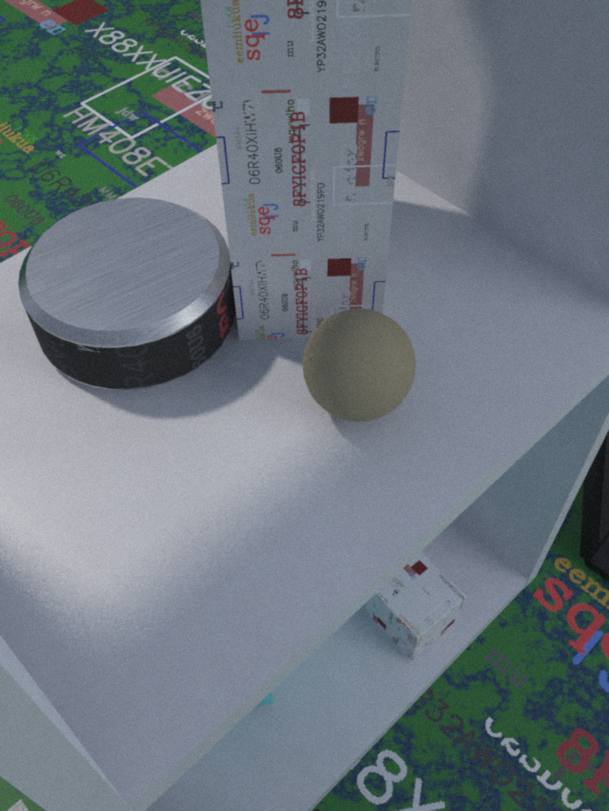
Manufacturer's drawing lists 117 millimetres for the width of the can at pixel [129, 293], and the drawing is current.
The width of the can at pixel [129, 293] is 117 millimetres.
